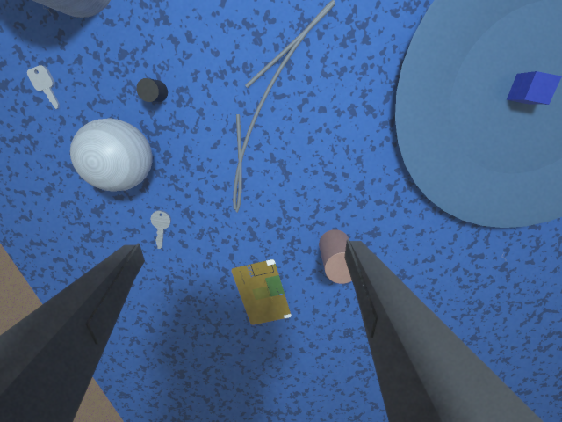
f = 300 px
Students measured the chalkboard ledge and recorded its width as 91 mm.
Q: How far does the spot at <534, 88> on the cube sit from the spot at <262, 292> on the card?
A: 339 mm
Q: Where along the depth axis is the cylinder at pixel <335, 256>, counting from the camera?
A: 289 mm
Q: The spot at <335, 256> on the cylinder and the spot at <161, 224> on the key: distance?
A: 195 mm
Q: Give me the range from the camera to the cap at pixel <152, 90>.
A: 270 mm
